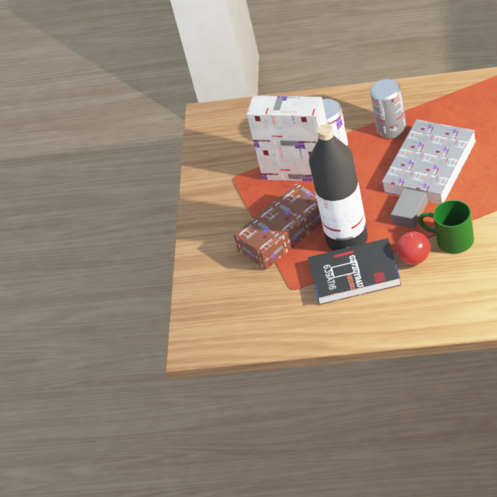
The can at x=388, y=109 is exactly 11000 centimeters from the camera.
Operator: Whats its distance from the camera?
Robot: About 365 centimeters, going by the photo. Is 11000 centimeters a typo?
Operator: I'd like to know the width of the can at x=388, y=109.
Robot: About 6 centimeters across.
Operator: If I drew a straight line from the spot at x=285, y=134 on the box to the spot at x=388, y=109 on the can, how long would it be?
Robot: Just about 24 centimeters.
